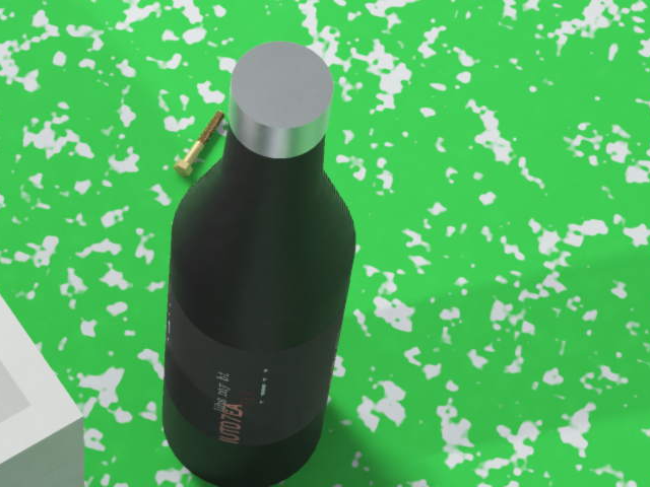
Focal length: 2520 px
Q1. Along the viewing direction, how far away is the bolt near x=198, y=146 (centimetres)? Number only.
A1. 98.3

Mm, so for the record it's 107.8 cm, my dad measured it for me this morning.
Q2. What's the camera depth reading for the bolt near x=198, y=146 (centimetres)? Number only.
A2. 107.8

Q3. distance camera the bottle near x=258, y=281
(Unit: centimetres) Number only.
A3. 86.5

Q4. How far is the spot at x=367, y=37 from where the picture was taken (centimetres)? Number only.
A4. 111.8

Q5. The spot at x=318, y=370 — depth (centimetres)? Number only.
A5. 93.6

